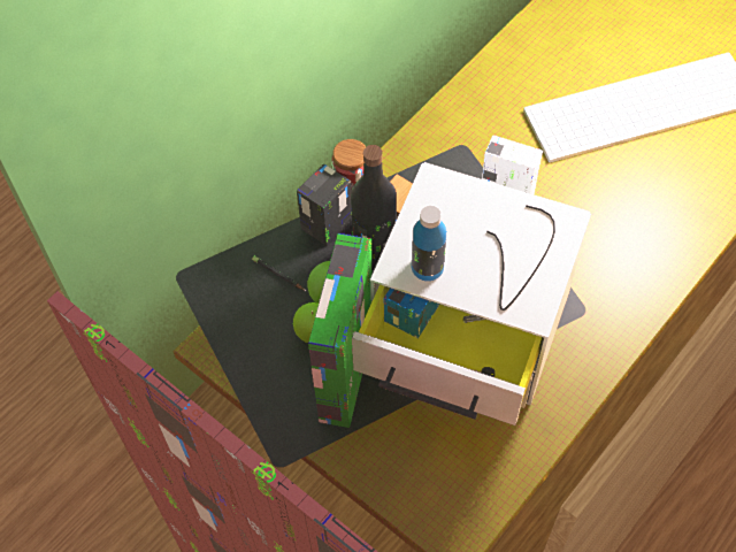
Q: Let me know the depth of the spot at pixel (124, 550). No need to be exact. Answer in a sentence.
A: Its depth is about 2.6 m.
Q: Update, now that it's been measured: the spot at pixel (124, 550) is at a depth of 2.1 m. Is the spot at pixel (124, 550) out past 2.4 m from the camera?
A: no
